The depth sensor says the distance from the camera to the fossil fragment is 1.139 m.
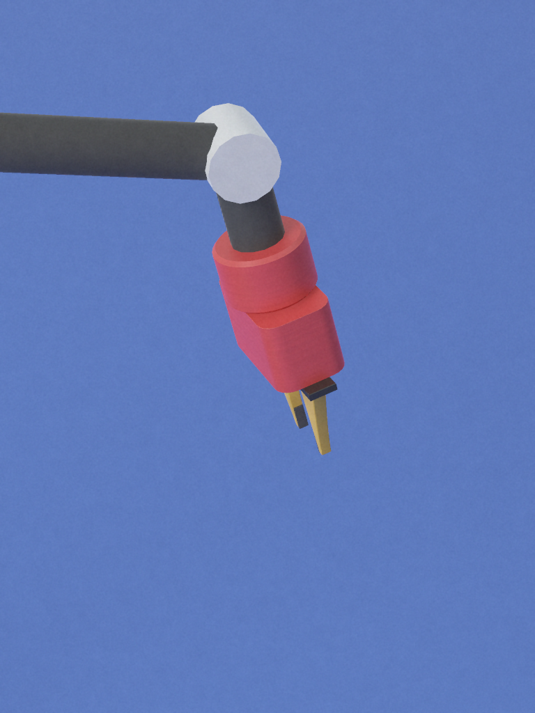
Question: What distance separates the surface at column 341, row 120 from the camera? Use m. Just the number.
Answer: 2.751

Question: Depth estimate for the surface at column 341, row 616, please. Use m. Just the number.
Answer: 1.748

